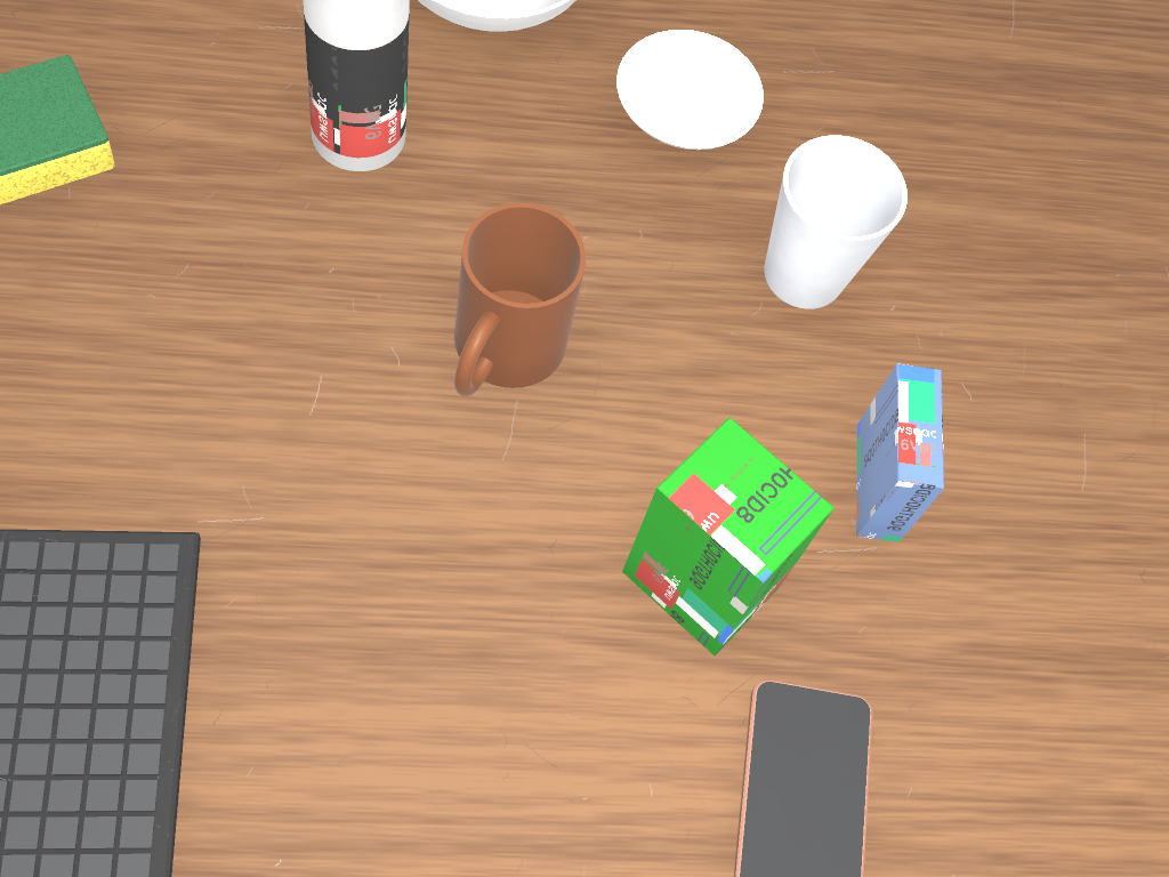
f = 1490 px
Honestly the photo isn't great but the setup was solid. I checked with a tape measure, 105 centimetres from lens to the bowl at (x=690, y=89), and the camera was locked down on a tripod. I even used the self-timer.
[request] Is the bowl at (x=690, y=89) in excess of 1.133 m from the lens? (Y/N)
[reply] N
